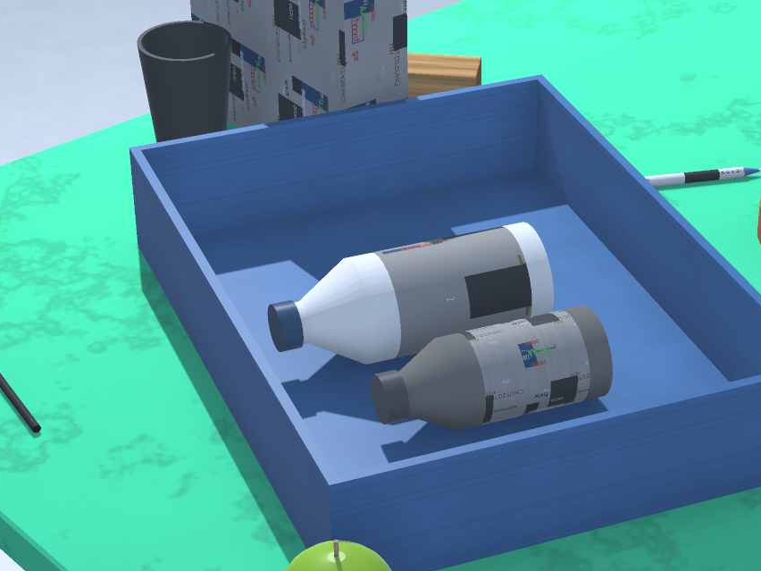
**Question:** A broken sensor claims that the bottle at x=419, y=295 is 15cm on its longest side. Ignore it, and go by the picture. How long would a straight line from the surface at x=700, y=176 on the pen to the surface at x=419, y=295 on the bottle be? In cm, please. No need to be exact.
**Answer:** Around 32cm.

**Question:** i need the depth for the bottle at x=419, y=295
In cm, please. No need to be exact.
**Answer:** Its depth is about 130cm.

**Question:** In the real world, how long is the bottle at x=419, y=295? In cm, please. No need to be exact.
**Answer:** close to 18cm

